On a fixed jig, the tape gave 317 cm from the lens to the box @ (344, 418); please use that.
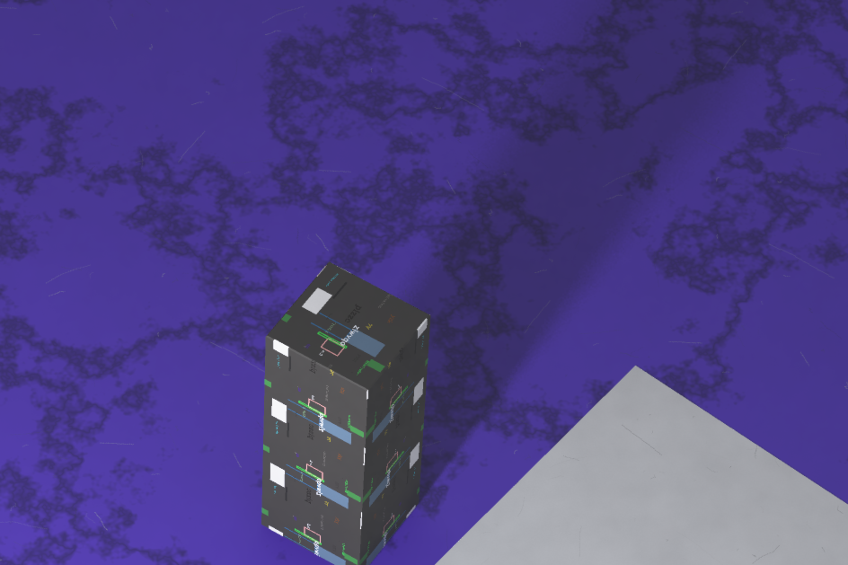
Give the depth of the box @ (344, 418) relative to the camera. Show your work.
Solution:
Depth = 317.0 cm, as given
Answer: 317.0 cm
